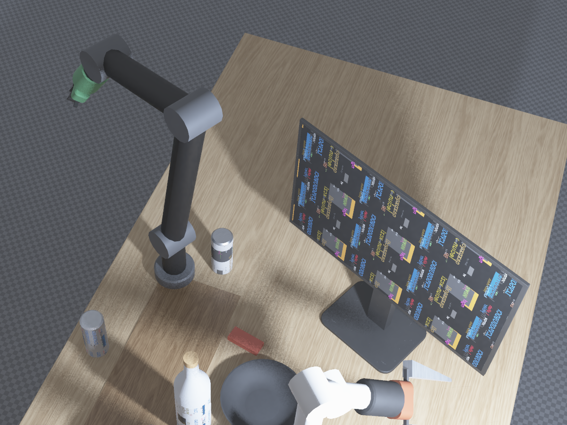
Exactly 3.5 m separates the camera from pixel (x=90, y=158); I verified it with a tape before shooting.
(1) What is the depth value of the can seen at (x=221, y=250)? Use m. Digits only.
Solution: 2.07
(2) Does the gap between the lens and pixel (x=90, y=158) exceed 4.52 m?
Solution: no
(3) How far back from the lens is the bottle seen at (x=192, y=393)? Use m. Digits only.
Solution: 1.75
